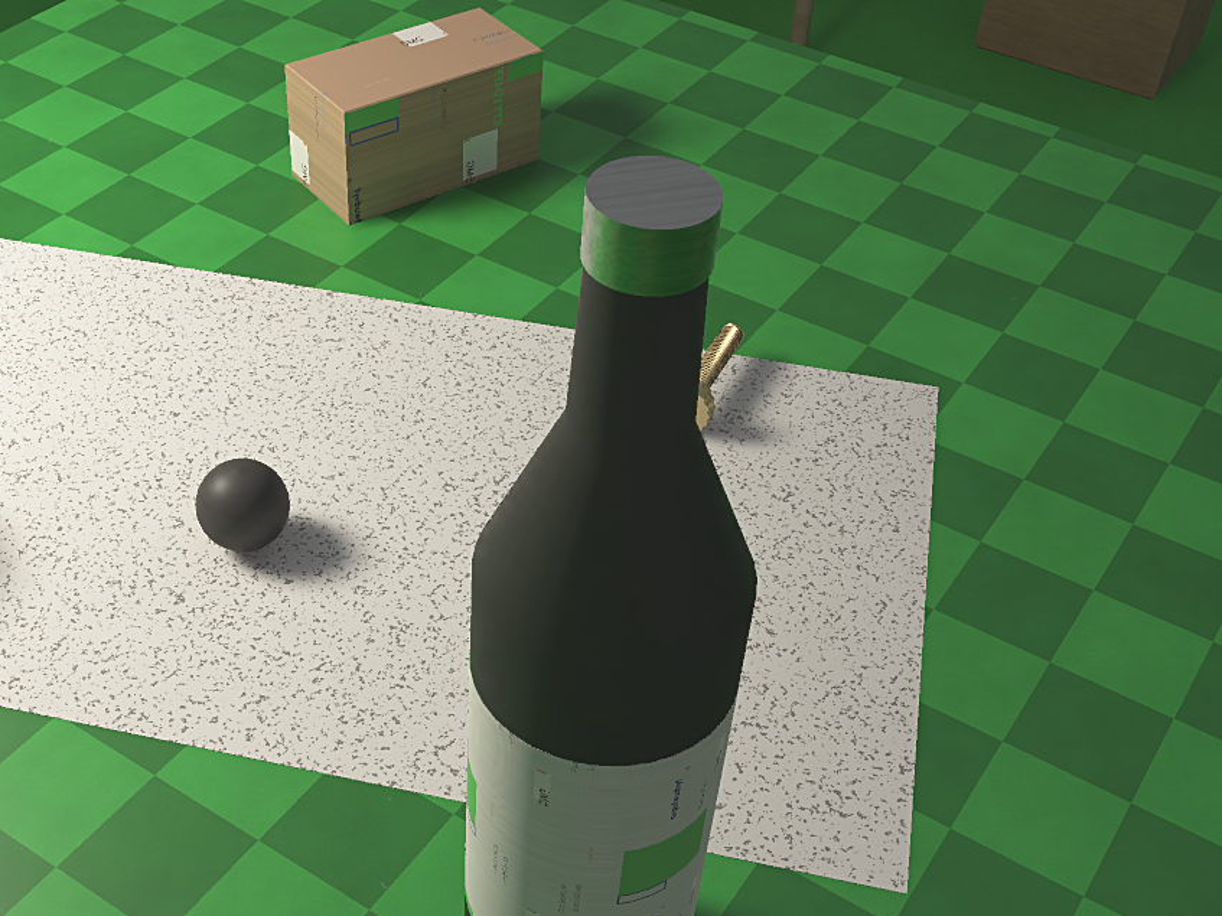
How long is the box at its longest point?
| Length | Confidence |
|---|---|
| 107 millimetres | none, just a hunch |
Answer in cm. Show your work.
Distance ≈ 89.8 cm
Edges: (291, 152), (541, 78)
Size in pixels = sqrt((541 - 291)^2 + (152 - 78)^2) = 261 px
Focal length ≈ 1620 px
Actual size = distance * size in pixels / focal length = 89.8 * 261 / 1620 = 14.5 cm
